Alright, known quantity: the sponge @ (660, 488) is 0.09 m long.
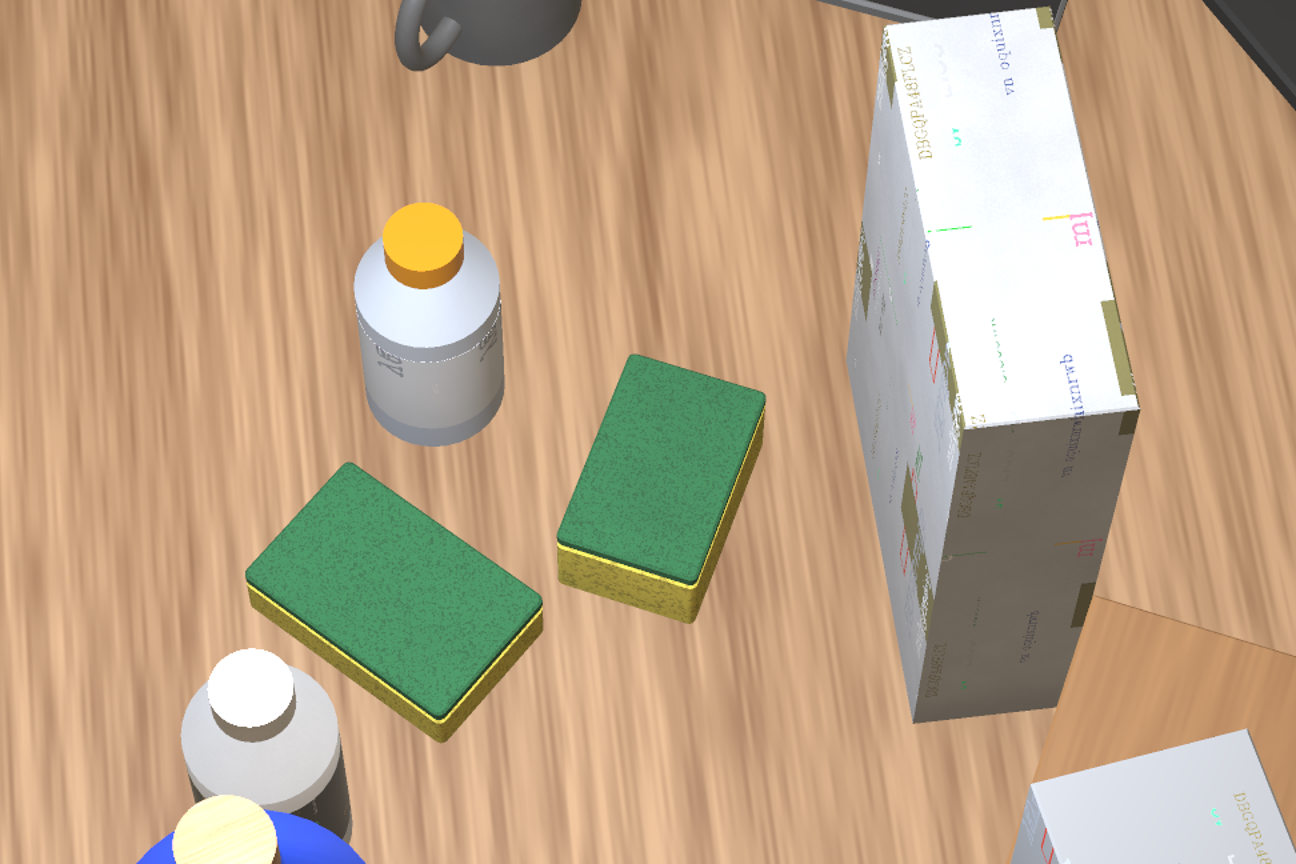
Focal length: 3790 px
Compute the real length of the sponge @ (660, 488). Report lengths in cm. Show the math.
True size = 9.0 cm (as stated)
There's nothing to calculate: the length is 9.0 cm.
